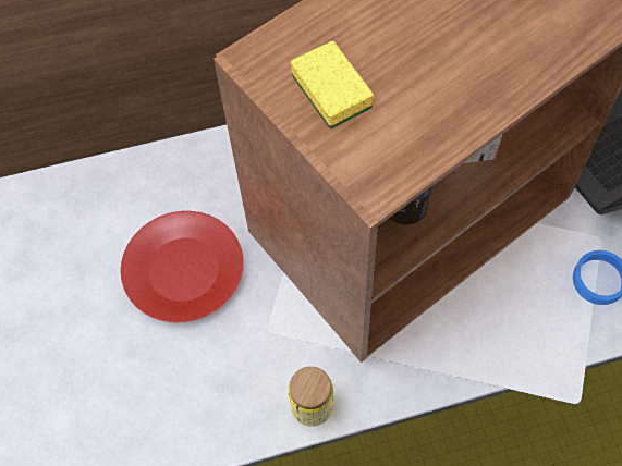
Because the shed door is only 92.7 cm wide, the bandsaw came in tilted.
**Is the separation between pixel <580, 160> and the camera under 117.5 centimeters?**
no

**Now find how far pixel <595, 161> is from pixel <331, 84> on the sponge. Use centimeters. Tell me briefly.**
My estimate is 72.5 centimeters.

